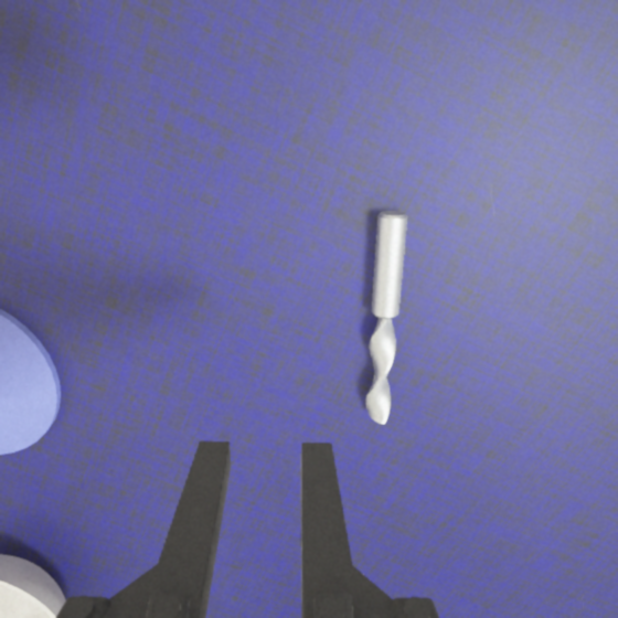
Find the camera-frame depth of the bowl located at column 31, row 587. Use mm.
284 mm
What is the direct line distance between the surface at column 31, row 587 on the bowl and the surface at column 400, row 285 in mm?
276 mm
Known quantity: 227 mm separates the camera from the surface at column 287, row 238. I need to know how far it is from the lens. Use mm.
227 mm
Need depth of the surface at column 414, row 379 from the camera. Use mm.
253 mm
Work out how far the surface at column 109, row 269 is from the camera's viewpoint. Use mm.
237 mm
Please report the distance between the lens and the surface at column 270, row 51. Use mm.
197 mm
